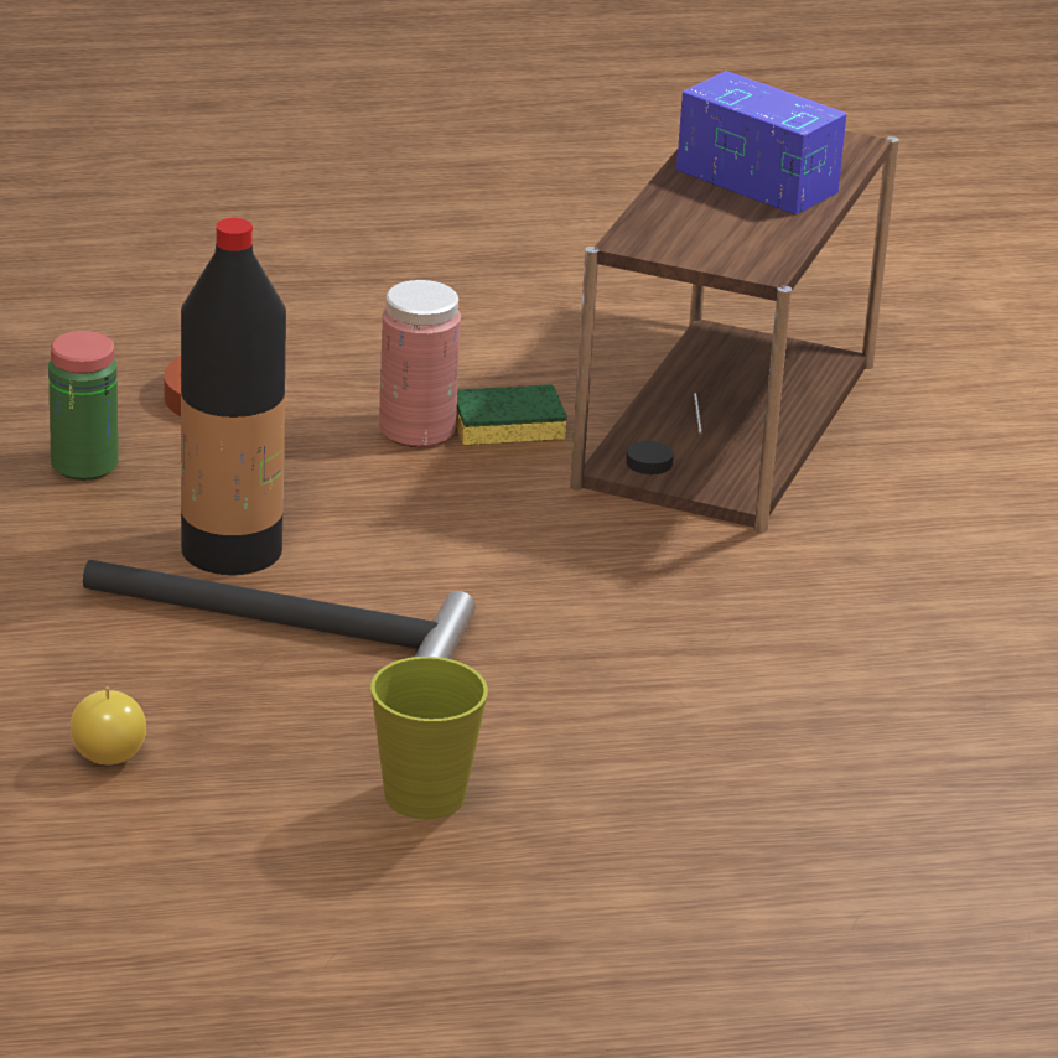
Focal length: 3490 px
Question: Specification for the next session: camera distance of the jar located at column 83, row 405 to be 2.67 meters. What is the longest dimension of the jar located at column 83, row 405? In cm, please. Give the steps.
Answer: Depth ≈ 310.5 cm
Opposite edges: (82, 331), (84, 479)
Size in the image = √((84 − 82)² + (479 − 331)²) = 148 px
True size = depth × size in the image ÷ focal length = 310.5 × 148 ÷ 3490 = 13.2 cm
